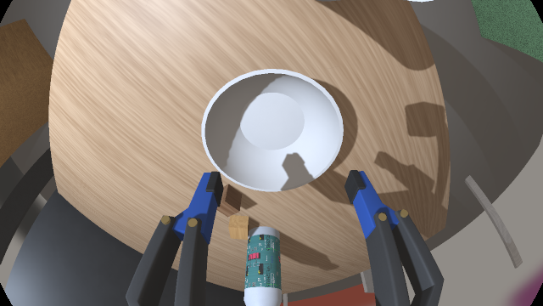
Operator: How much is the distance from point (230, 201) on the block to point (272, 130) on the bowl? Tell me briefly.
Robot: Just about 3.9 inches.
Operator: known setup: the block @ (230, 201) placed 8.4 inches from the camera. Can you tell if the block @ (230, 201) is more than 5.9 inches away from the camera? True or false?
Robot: True
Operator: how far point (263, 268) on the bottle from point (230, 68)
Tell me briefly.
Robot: It comes to 9.9 inches.
